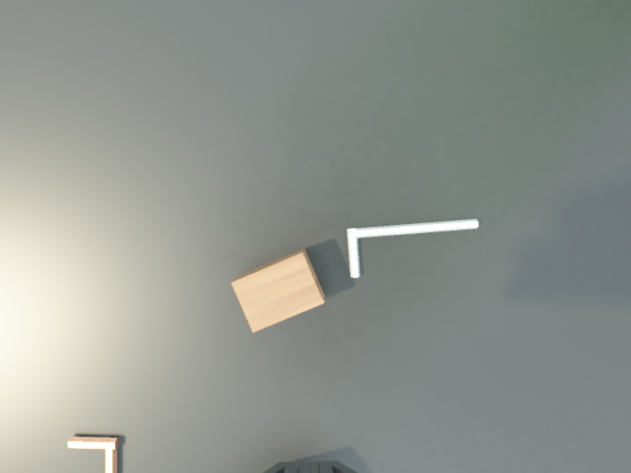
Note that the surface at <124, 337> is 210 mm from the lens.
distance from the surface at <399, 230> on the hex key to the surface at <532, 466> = 100 mm
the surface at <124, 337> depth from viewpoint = 210 mm
